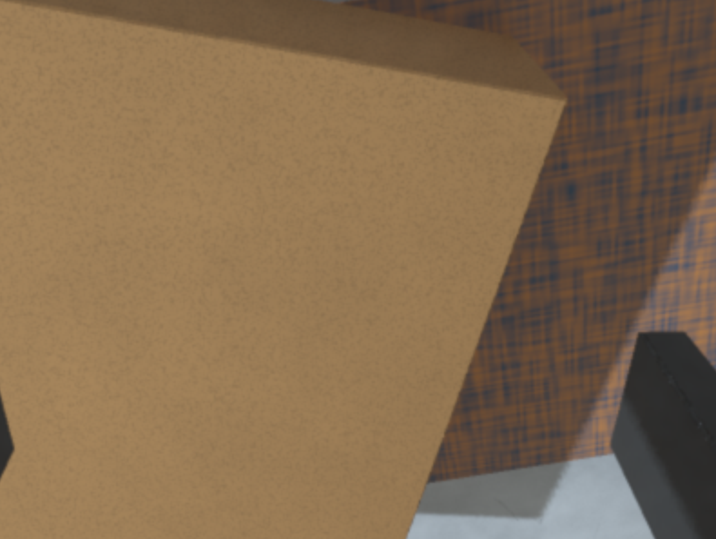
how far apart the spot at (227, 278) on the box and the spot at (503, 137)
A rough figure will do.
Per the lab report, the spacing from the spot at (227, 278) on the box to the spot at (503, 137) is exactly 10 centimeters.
10 centimeters
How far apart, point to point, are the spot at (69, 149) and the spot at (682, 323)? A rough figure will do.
29 centimeters
